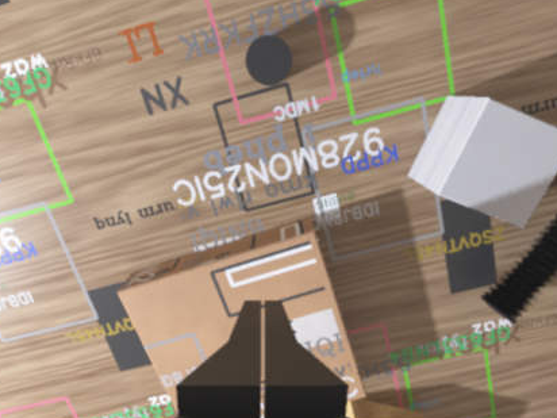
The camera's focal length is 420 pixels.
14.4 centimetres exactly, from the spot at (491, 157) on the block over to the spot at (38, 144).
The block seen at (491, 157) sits 11.8 centimetres from the camera.
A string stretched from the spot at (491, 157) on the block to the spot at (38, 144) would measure 14.4 centimetres.
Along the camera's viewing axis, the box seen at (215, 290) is 14.1 centimetres out.
